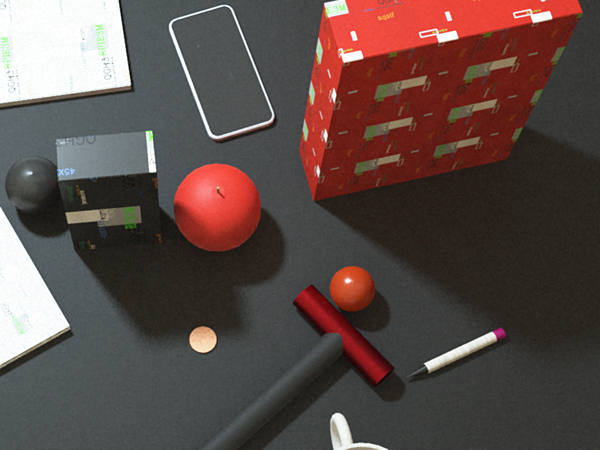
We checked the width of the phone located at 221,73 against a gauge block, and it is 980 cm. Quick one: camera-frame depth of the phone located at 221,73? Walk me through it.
980 cm can't be right, so I'll go by the picture.
Actual size ≈ 7.1 cm
Edges: (189, 84), (253, 60)
Apparent size = sqrt((253 - 189)^2 + (84 - 60)^2) = 68 px
Focal length ≈ 1340 px
Distance = focal length * actual size / apparent size = 1340 * 7.1 / 68 = 139.9 cm
